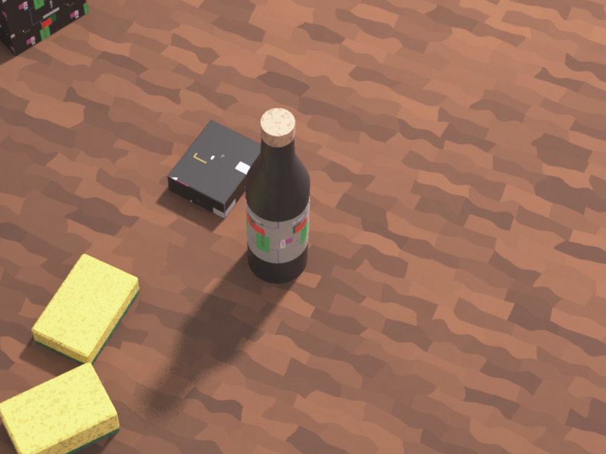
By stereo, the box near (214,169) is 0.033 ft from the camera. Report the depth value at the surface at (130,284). About 4.8 ft.
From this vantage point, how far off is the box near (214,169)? I think there's been a mix-up: it looks like 5 ft, not 0.033 ft.
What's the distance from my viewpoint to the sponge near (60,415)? It's 4.5 ft away.
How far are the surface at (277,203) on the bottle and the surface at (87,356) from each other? 0.8 ft or so.
